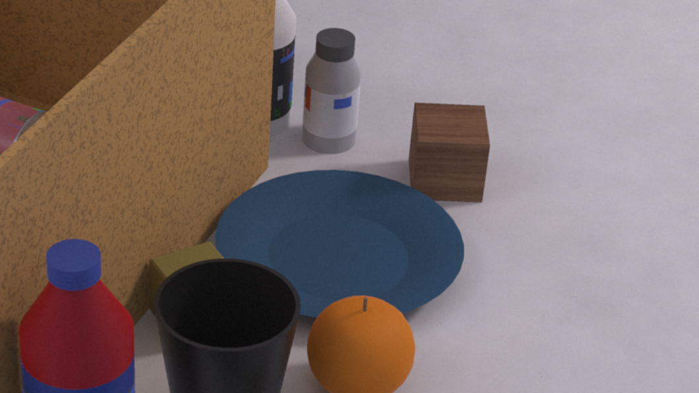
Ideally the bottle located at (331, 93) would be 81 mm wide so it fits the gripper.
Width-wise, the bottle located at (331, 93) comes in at 42 mm.
